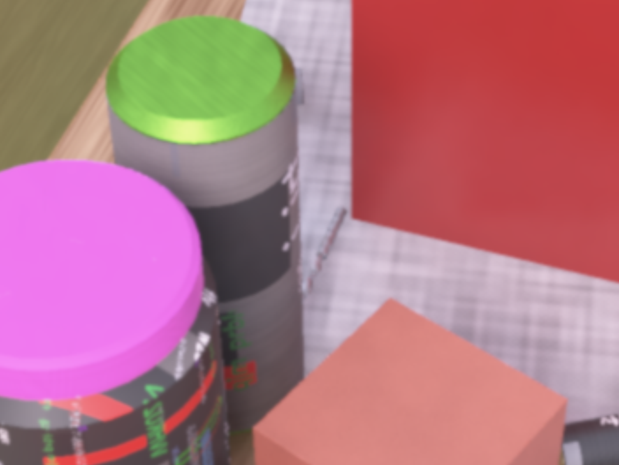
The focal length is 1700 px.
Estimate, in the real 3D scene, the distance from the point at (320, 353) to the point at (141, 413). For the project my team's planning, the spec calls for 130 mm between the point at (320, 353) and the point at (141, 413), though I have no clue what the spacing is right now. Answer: 159 mm
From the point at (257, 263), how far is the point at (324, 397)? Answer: 44 mm
